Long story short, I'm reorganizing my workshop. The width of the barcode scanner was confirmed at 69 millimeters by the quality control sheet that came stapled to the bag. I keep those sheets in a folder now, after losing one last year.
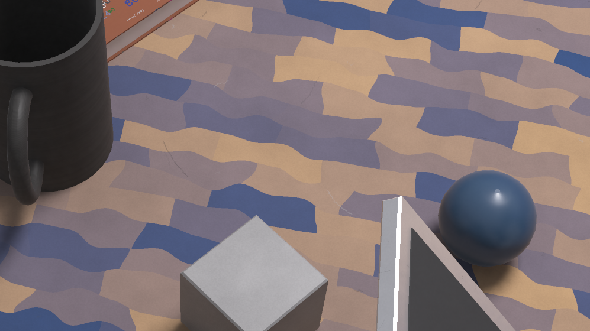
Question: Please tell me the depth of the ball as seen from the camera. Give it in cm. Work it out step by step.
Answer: Physical size ≈ 4.9 cm
Endpoints: (438, 218), (536, 218)
Size in the image = 536 - 438 = 98 px
Focal length ≈ 1200 px
Distance = focal length · physical size / size in the image = 1200 · 4.9 / 98 = 60.0 cm
